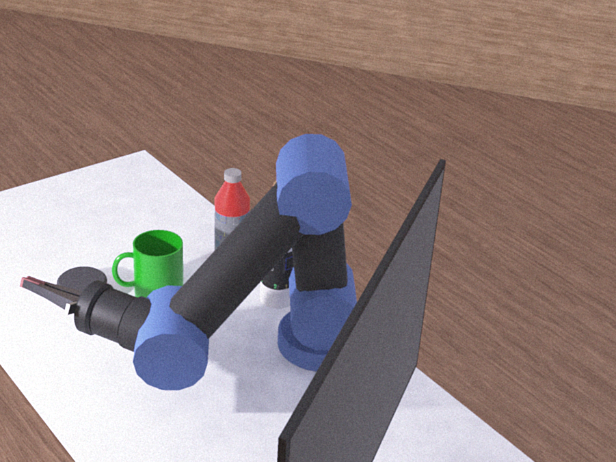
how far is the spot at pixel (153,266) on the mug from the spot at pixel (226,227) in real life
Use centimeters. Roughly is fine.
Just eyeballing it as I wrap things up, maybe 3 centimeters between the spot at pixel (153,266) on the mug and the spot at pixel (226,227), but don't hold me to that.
Roughly 17 centimeters in a straight line.
